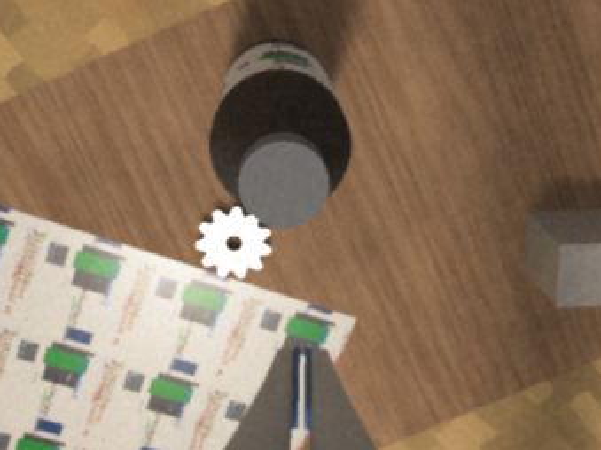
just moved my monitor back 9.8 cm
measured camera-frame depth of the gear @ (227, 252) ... 46 cm
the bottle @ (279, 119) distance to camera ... 30 cm
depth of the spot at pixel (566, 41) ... 44 cm
